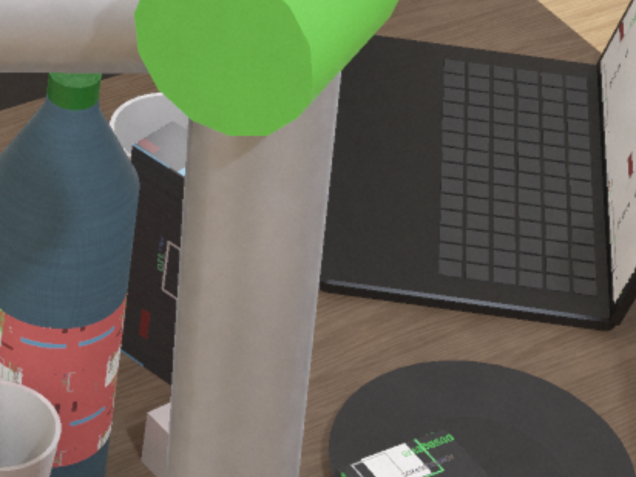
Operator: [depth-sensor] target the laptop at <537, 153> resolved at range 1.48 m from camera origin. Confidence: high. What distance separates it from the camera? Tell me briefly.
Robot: That's 1.48 m.
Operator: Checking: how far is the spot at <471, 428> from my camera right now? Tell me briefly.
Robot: It's 1.31 m away.
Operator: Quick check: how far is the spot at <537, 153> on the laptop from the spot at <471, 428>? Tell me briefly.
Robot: 0.23 m
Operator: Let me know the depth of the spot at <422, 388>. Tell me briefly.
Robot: The depth is 1.32 m.
